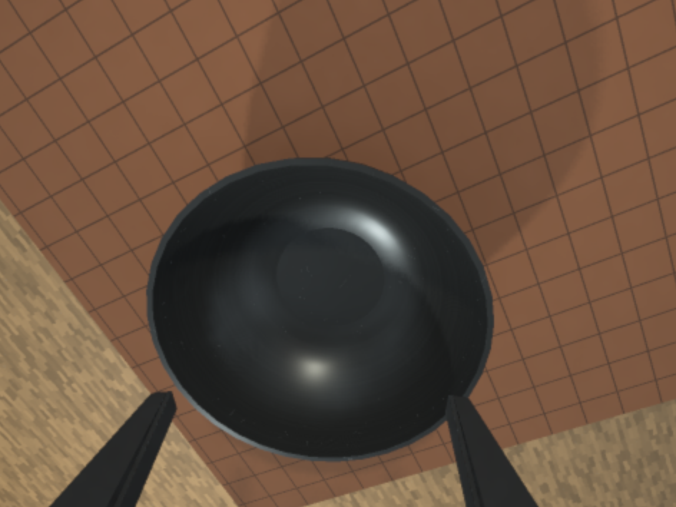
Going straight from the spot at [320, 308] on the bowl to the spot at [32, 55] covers 0.212 metres.
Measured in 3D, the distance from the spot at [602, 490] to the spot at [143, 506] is 1.573 metres.
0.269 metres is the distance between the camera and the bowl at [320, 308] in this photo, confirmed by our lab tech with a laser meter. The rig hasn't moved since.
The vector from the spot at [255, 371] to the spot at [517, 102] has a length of 0.215 metres.
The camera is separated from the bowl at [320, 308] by 0.269 metres.
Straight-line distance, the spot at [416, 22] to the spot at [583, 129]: 0.105 metres.
